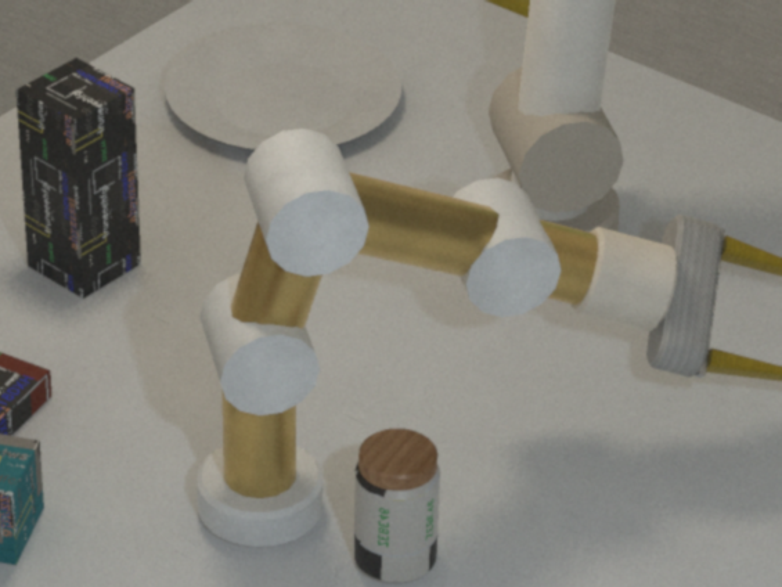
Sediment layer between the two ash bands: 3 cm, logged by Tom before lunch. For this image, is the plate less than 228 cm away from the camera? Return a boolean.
False
